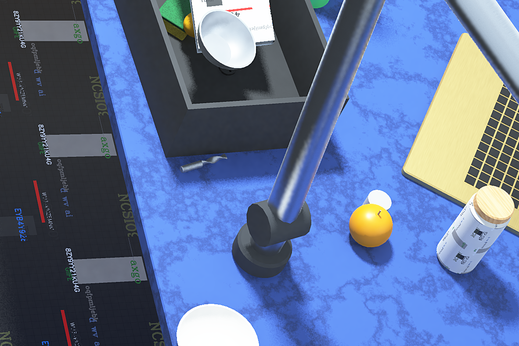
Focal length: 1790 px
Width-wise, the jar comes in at 0.06 meters.
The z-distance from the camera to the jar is 2.59 meters.
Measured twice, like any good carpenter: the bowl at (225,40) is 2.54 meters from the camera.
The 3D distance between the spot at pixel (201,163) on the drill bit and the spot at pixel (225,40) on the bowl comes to 0.19 meters.
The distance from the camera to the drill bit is 2.49 meters.
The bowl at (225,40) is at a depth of 2.54 meters.
